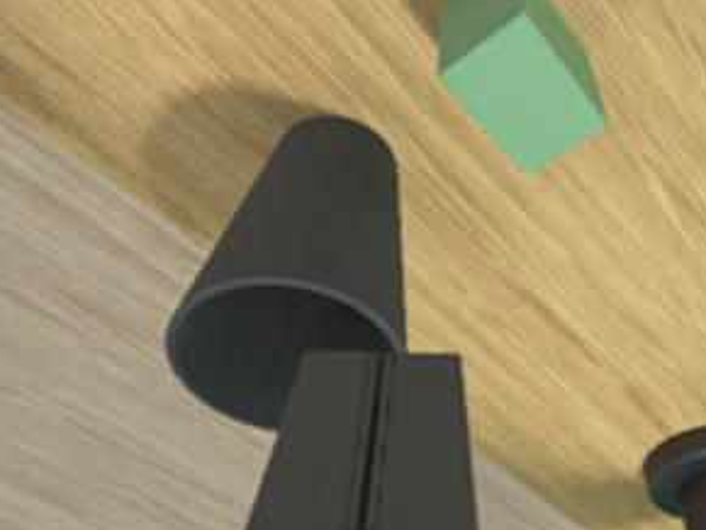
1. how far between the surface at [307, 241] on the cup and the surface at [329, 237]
0.8 centimetres
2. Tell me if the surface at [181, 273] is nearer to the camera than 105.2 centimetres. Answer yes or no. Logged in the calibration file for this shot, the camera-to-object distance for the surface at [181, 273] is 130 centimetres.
no
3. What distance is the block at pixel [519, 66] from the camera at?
22 centimetres
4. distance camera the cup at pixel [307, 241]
22.7 centimetres
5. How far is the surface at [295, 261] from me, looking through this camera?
21.8 centimetres
